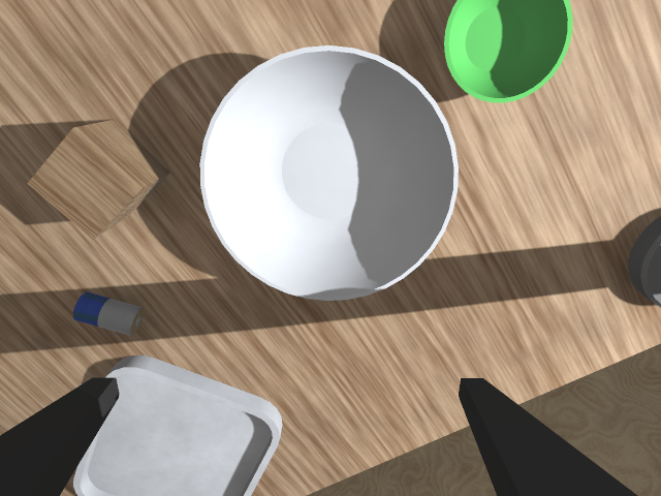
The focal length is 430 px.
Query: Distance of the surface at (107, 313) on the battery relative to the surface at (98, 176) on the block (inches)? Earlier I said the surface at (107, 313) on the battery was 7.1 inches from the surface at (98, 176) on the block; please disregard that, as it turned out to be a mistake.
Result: Just about 5.4 inches.
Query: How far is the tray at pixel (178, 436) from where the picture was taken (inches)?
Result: Around 17.6 inches.
